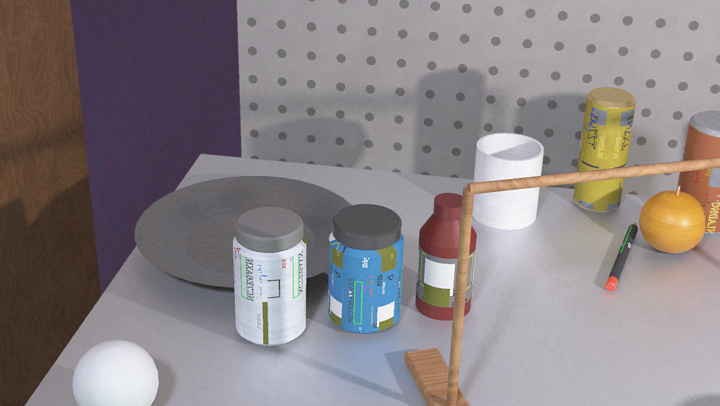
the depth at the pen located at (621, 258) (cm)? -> Approx. 107.8 centimeters
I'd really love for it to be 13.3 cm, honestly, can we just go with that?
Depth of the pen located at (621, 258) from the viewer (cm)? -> Approx. 107.8 centimeters
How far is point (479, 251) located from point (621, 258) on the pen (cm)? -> Approx. 14.5 centimeters
